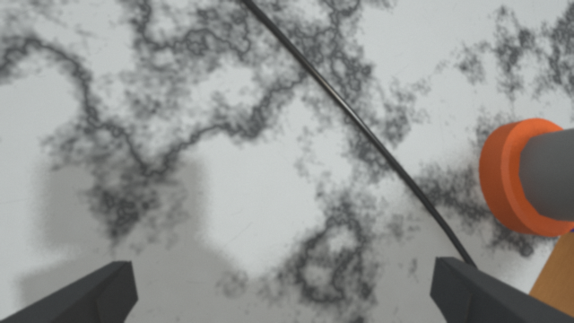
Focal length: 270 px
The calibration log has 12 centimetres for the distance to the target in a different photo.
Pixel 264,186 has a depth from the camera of 16.3 centimetres.
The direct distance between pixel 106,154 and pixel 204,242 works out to 7 centimetres.
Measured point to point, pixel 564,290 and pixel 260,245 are 155.6 centimetres apart.
